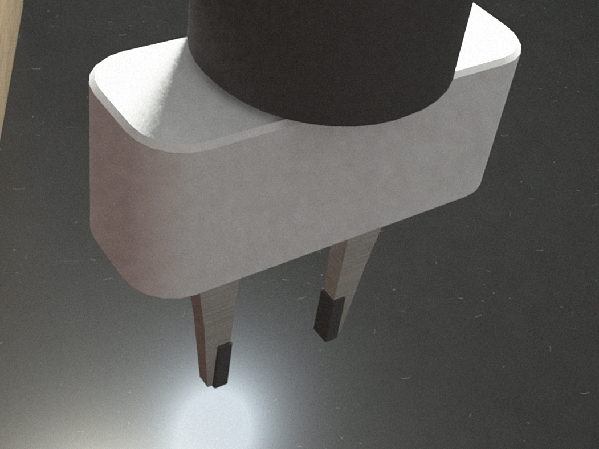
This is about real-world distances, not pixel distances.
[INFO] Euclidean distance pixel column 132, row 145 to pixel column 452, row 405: 120.7 centimeters
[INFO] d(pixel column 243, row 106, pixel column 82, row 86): 144 centimeters
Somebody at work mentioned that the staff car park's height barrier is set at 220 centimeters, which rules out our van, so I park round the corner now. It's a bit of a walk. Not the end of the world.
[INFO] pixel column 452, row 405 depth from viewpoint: 140.2 centimeters
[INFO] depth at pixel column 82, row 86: 165.1 centimeters
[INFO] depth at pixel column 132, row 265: 27.6 centimeters
